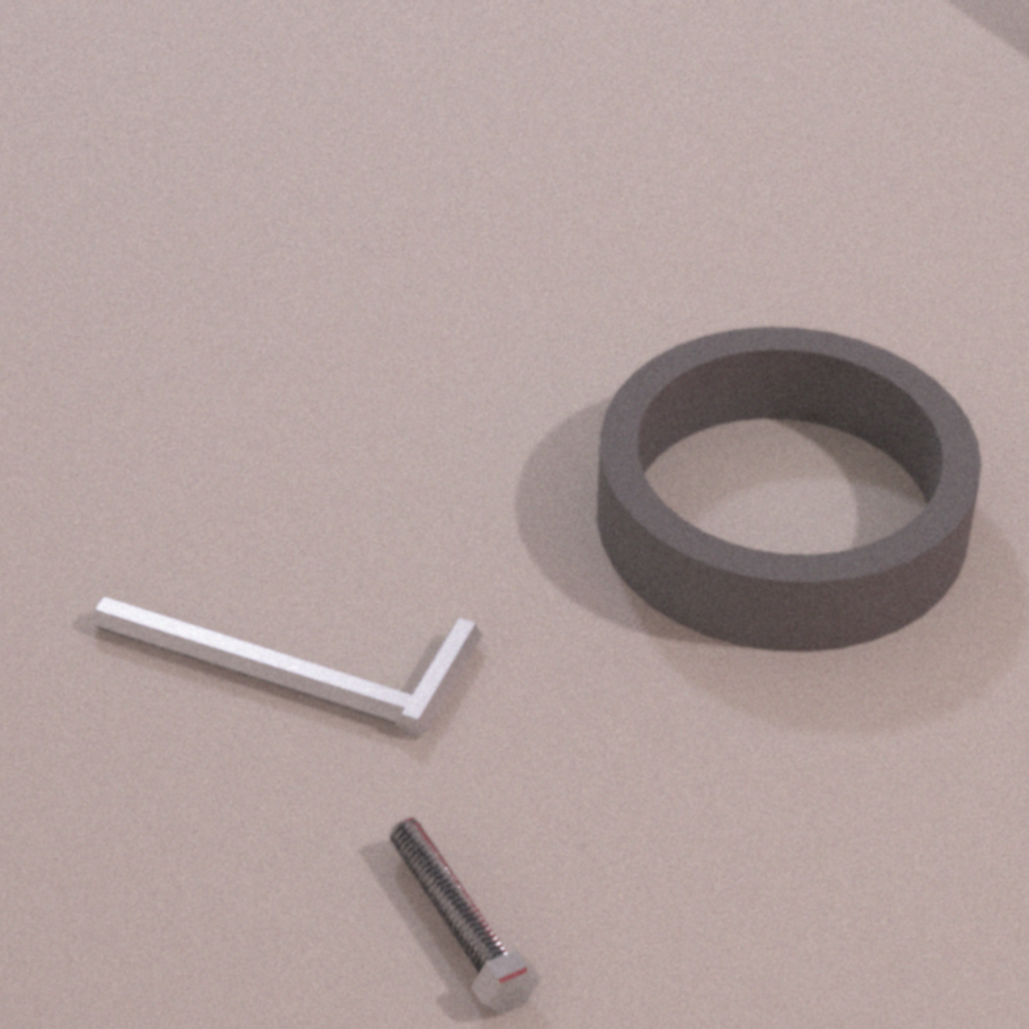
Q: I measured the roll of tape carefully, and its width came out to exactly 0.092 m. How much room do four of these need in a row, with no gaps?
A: 0.368 m
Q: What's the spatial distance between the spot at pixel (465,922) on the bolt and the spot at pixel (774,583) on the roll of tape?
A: 0.117 m
